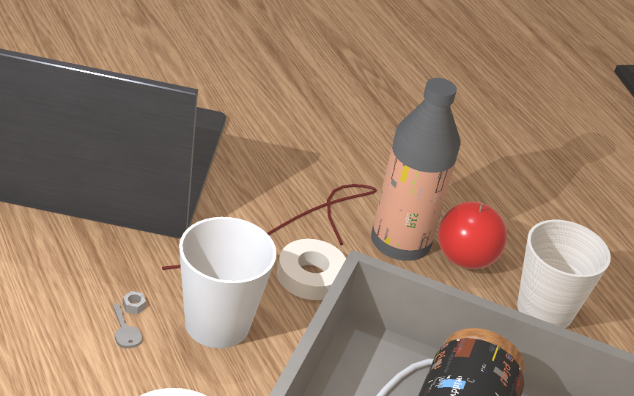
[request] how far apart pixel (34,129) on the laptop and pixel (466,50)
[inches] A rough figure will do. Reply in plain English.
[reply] A string stretched from pixel (34,129) on the laptop to pixel (466,50) would measure 26 inches.
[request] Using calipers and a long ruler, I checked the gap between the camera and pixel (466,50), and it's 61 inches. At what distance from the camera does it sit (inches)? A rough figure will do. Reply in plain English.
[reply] Pixel (466,50) is at a depth of 61 inches.
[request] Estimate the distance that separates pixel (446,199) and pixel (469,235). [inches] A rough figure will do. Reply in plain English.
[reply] As the crow flies, pixel (446,199) to pixel (469,235) is 5 inches.
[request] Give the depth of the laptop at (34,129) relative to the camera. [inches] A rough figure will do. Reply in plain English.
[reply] The scene depth at the laptop at (34,129) is 43 inches.
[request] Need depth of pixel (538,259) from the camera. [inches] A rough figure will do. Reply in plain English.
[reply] The distance from the camera to pixel (538,259) is 44 inches.
